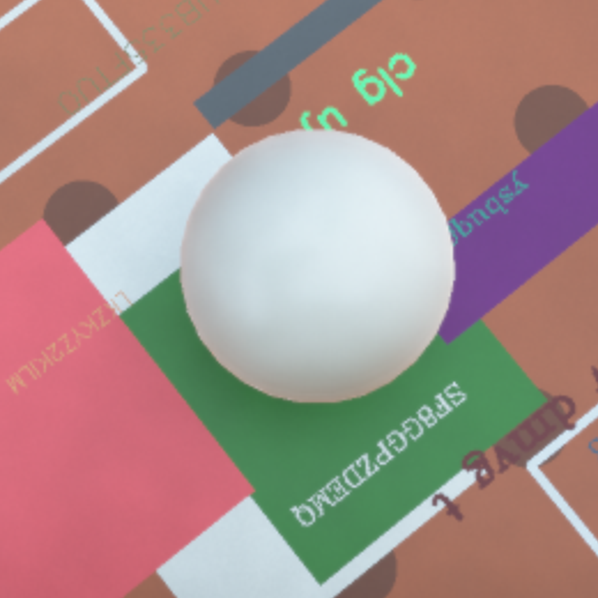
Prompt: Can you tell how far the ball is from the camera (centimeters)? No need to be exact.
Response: Roughly 39 cm

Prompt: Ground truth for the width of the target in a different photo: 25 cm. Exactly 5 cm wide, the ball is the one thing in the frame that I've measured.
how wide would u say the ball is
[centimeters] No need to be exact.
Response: 5 cm

